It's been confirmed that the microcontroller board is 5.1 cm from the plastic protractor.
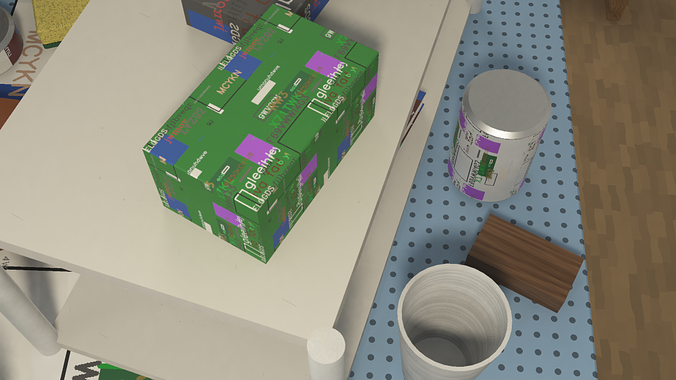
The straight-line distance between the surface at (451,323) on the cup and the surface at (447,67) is 28.4 cm.
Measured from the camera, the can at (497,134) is 62.3 cm away.
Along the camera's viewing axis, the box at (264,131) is 41.6 cm out.
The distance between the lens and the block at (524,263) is 65.6 cm.
